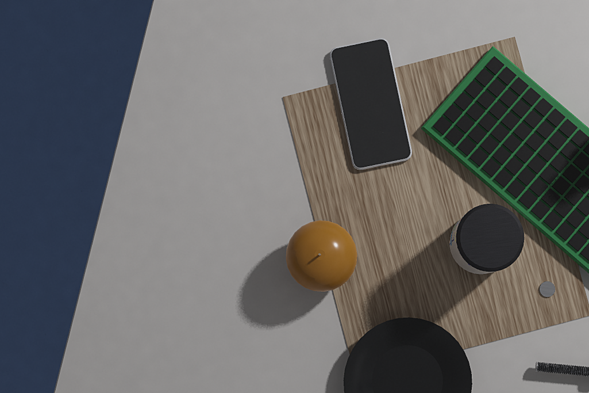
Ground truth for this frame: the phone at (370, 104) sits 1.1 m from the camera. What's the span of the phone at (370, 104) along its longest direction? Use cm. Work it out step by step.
Distance ≈ 110.0 cm (as stated)
Edges: (358, 43), (383, 165)
Size in pixels = √((383 − 358)² + (165 − 43)²) = 125 px
Focal length ≈ 1040 px
True size = distance × size in pixels / focal length = 110.0 × 125 / 1040 = 13.2 cm
